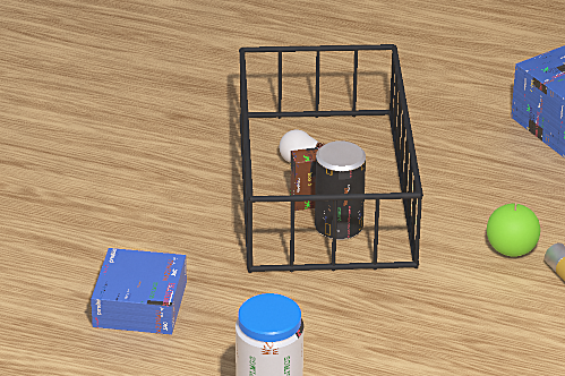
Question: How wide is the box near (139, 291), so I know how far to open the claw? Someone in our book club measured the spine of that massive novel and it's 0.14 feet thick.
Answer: 0.4 feet.

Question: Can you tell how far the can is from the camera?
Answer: 8.5 feet.

